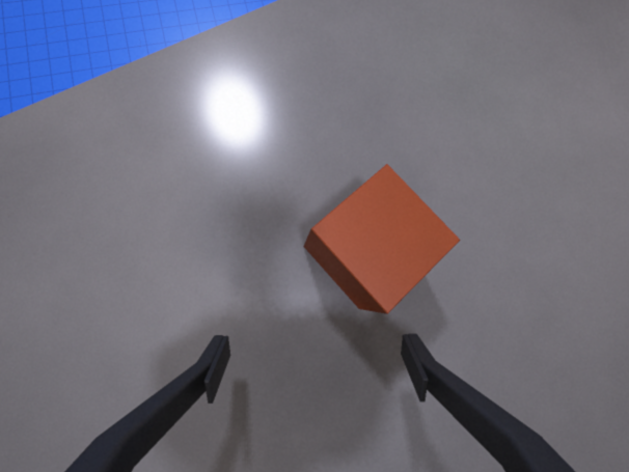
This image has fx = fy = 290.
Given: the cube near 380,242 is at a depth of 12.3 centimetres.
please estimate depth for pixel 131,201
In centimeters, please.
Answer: approx. 16.1 centimetres
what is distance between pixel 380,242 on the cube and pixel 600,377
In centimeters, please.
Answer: approx. 16.1 centimetres
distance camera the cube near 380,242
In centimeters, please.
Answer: 12.3 centimetres
